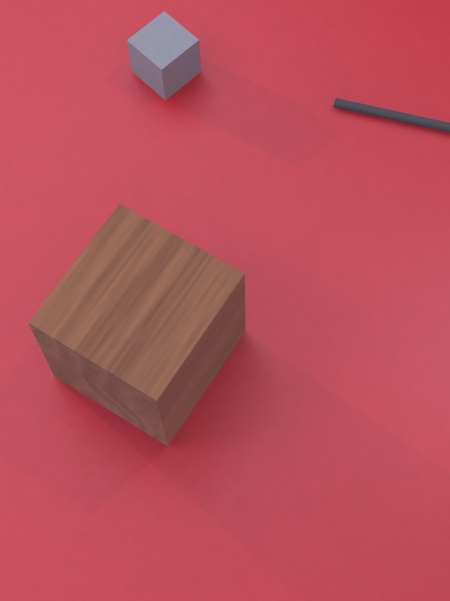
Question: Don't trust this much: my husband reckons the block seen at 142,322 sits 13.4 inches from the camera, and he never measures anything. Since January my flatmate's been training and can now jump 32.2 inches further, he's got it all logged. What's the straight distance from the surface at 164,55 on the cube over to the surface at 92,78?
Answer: 1.7 inches.

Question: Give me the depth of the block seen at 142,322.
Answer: 15.4 inches.

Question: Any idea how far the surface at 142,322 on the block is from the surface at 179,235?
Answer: 3.5 inches.

